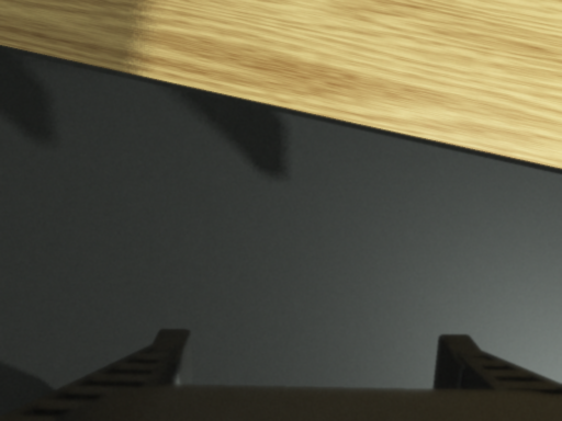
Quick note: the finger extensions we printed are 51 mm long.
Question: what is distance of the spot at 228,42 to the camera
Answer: 994 mm

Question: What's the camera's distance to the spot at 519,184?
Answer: 155 mm

